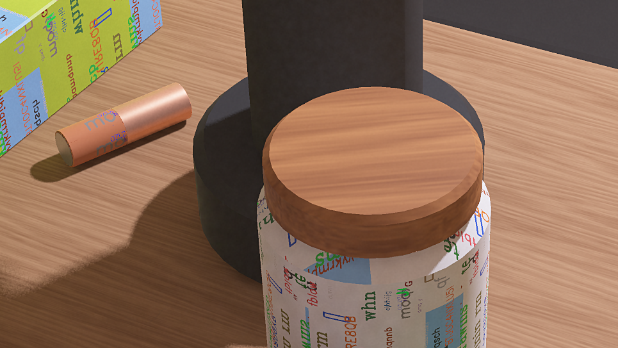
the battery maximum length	5.2 centimetres.
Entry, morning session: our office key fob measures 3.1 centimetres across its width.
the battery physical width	1.4 centimetres.
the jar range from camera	45.6 centimetres.
